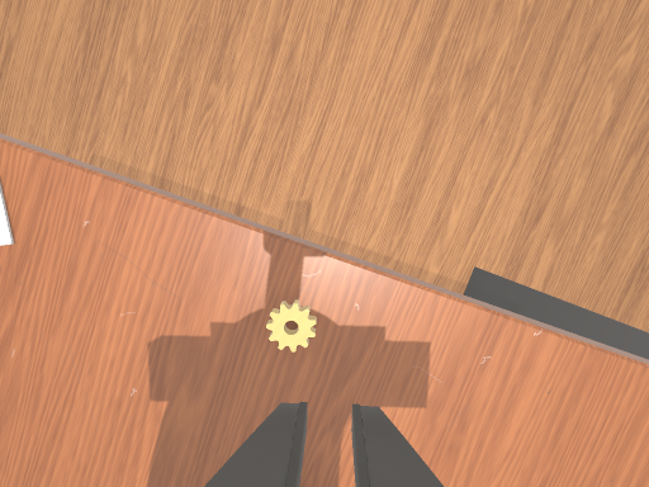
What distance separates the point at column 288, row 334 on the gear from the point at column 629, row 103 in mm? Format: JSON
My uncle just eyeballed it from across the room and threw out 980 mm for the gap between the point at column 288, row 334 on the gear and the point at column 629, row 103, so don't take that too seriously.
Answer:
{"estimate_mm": 1391}
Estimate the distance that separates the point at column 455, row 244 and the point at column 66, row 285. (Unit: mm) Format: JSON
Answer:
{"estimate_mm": 1064}
